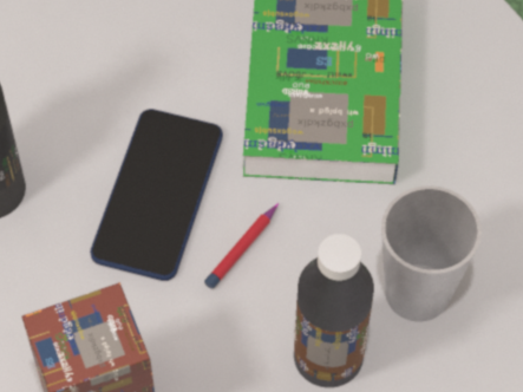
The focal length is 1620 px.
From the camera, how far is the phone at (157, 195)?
1.35 m.
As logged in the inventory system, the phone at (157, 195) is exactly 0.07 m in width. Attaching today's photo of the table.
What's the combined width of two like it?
0.14 m.
